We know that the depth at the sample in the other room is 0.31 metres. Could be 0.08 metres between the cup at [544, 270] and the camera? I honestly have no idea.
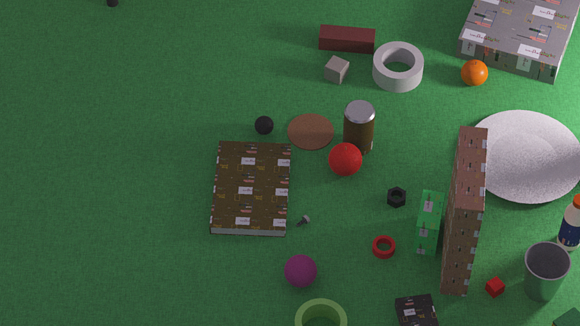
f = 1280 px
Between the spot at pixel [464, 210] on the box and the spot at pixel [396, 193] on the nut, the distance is 0.39 metres.
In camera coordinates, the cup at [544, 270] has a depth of 2.58 metres.
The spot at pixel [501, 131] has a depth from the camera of 2.82 metres.
